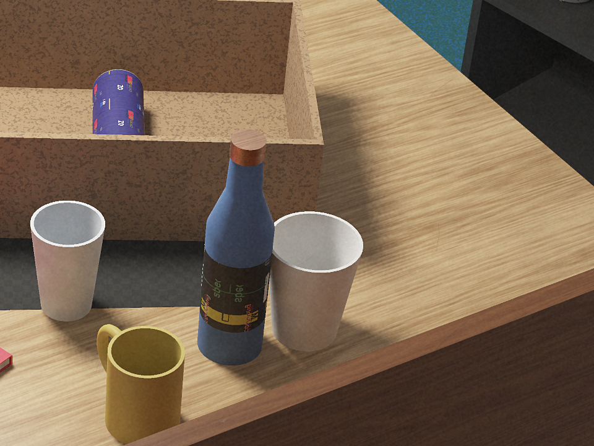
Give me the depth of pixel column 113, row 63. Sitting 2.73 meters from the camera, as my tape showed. It's 2.73 meters, as stated.
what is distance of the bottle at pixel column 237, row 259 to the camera It's 2.21 meters away.
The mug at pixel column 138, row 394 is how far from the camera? The camera is 2.14 meters from the mug at pixel column 138, row 394.
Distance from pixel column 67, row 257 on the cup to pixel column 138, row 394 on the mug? 0.23 meters
